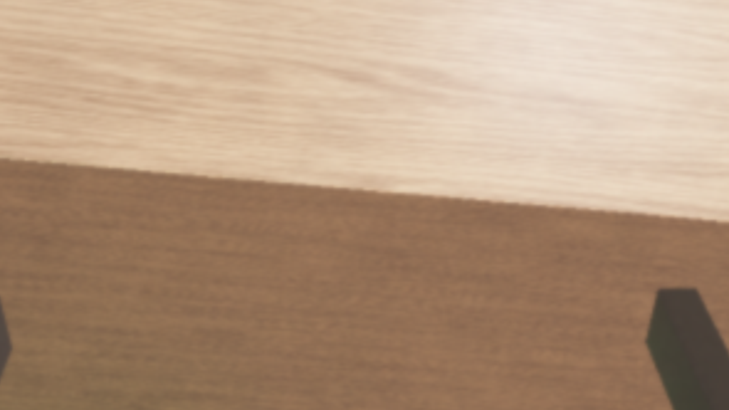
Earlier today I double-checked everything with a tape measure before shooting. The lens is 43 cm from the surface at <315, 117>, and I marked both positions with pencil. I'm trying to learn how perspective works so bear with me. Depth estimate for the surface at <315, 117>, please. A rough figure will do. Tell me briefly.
The z-distance from the camera to the surface at <315, 117> is 43 cm.
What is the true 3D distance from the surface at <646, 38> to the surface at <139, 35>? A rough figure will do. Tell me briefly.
As the crow flies, the surface at <646, 38> to the surface at <139, 35> is 22 cm.
